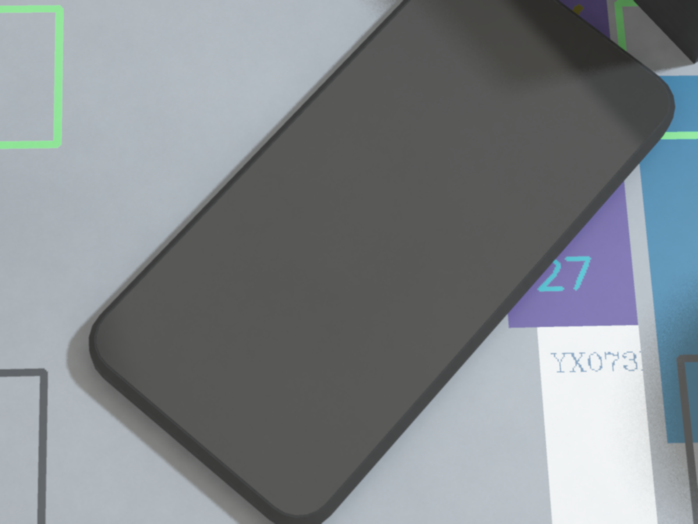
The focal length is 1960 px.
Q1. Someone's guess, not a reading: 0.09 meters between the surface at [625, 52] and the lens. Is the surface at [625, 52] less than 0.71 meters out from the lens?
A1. Yes

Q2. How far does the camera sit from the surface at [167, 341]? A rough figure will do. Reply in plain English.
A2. 0.47 meters or so.

